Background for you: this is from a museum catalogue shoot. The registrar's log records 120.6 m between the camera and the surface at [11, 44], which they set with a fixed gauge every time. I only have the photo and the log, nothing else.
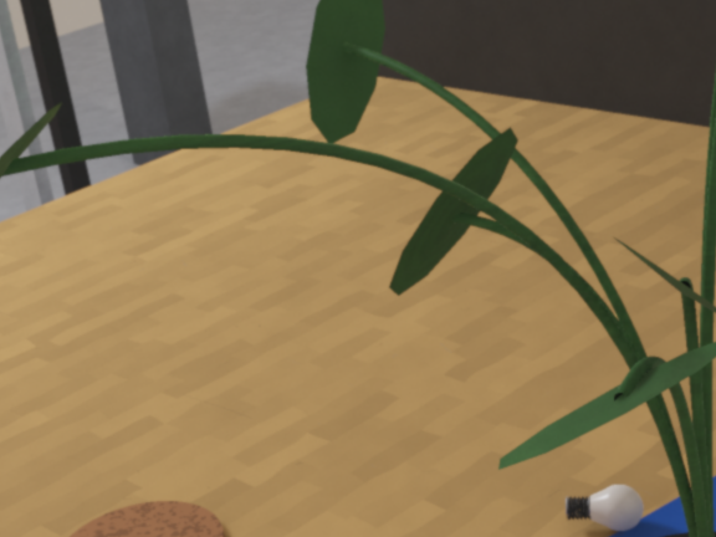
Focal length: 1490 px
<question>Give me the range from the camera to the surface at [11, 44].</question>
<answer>120.6 m can't be right. It looks like about 120.6 inches.</answer>
